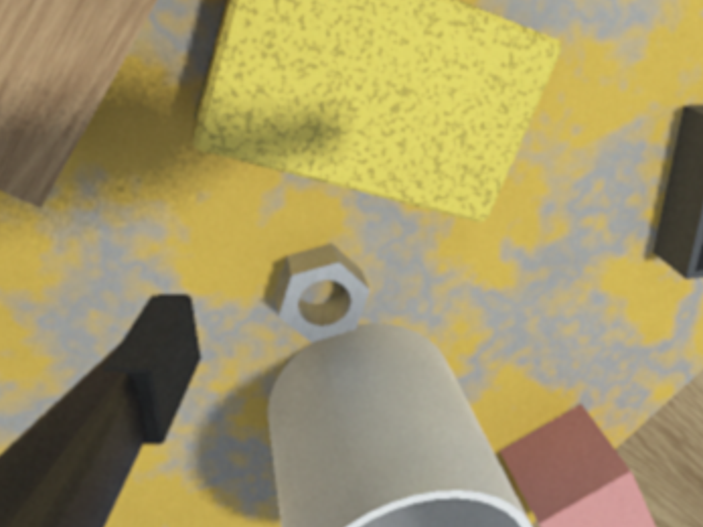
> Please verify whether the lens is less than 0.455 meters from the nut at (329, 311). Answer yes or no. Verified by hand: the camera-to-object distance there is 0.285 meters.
Yes
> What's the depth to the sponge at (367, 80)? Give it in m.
The camera is 0.222 meters from the sponge at (367, 80).
